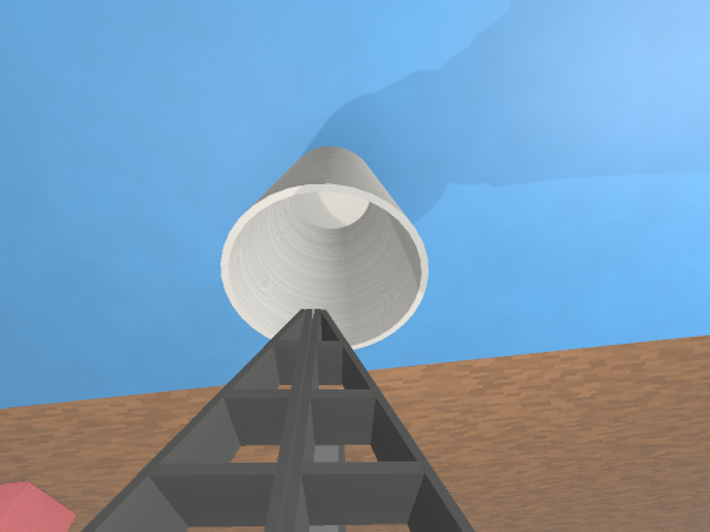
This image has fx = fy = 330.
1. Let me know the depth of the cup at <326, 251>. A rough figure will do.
0.22 metres
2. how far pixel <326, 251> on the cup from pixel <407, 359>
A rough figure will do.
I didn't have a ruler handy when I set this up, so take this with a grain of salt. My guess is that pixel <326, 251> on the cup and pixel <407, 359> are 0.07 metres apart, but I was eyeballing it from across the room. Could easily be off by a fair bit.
0.17 metres
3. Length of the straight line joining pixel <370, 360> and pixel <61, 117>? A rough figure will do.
0.3 metres
